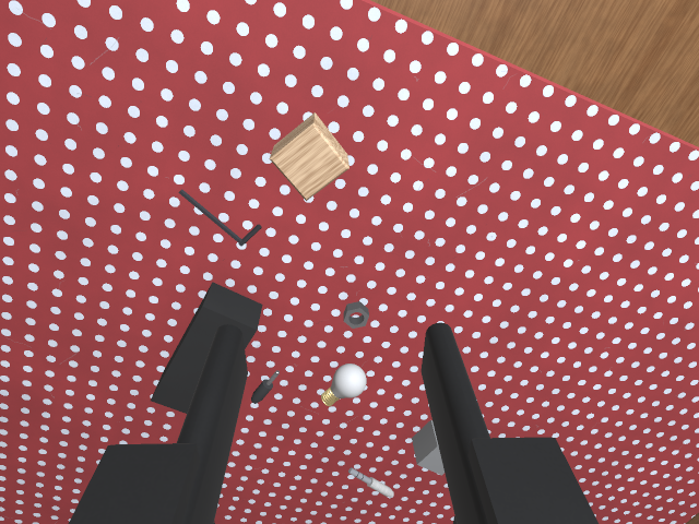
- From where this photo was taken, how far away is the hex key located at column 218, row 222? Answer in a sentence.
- The range from the camera to the hex key located at column 218, row 222 is 33.9 centimetres.
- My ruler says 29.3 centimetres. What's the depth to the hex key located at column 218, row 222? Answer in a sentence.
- The distance between the lens and the hex key located at column 218, row 222 is 29.3 centimetres.
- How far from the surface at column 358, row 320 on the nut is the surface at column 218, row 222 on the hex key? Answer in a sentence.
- A straight line from the surface at column 218, row 222 on the hex key to the surface at column 358, row 320 on the nut would be 12.2 centimetres long.
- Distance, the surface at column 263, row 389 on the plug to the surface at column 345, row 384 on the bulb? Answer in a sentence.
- The straight-line distance between the surface at column 263, row 389 on the plug and the surface at column 345, row 384 on the bulb is 6.8 centimetres.
